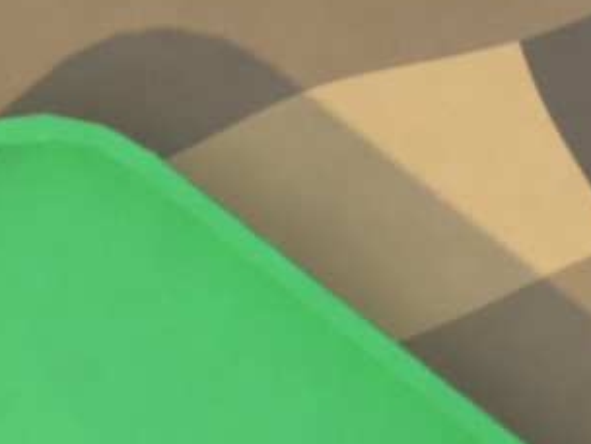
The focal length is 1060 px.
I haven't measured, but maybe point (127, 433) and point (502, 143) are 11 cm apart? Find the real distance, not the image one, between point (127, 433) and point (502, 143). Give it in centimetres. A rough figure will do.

~9 cm

